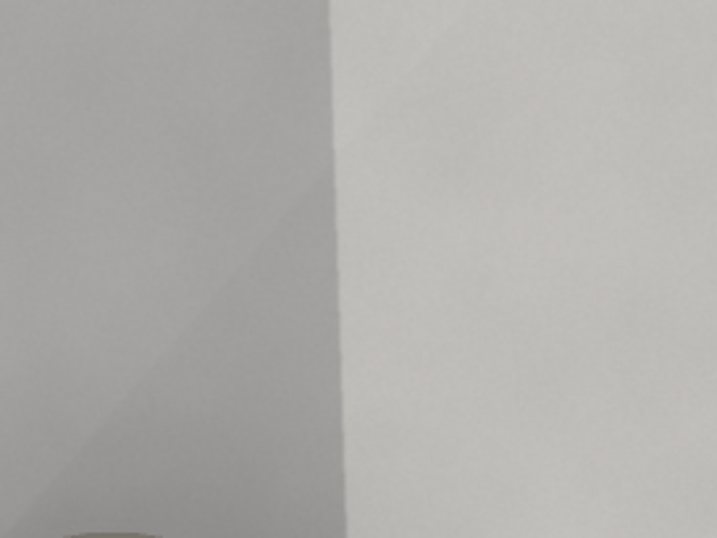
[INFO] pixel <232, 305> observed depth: 0.251 metres
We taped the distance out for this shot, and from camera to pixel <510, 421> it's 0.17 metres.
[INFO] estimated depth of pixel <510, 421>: 0.17 metres
